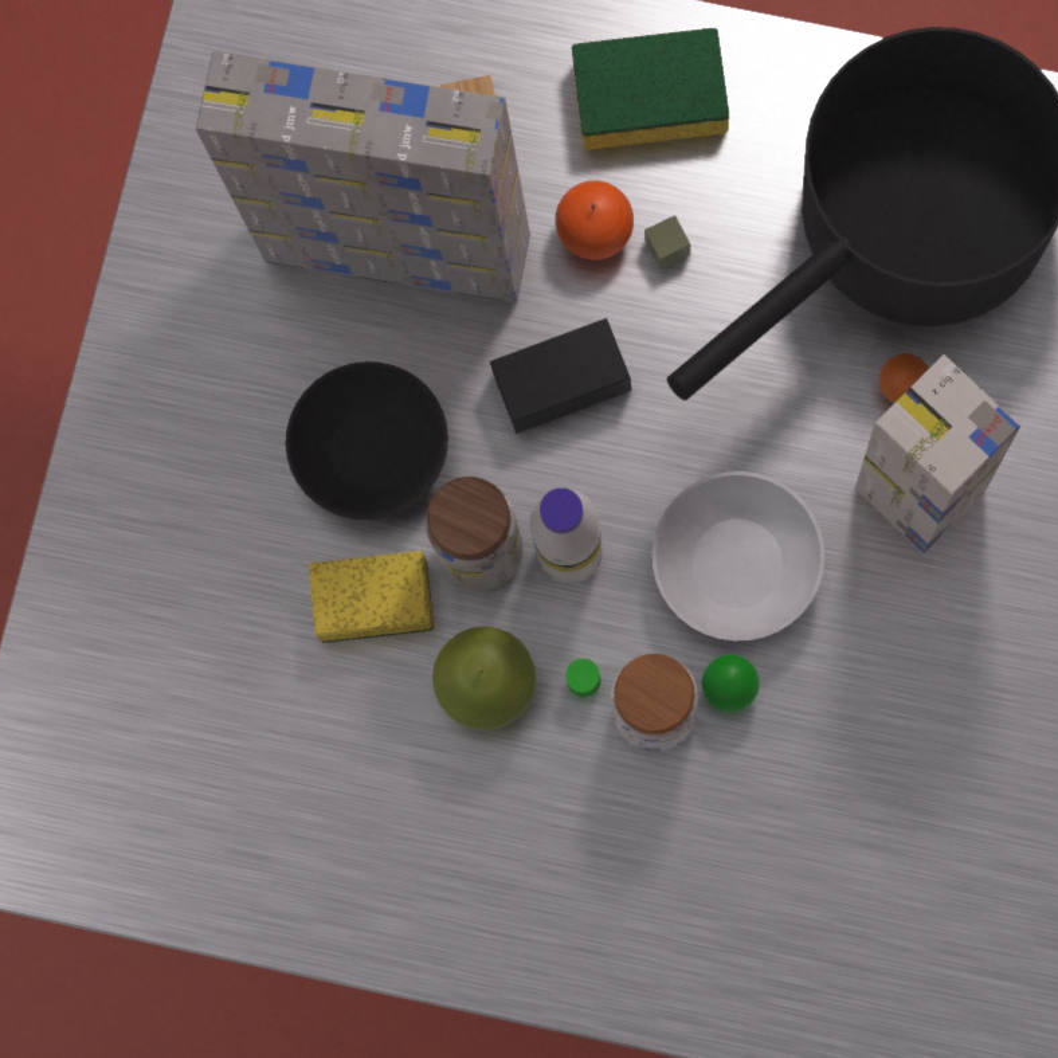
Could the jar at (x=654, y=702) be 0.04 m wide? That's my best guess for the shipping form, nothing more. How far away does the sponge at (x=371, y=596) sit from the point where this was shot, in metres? 1.9 m
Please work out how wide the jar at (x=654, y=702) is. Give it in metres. 0.06 m
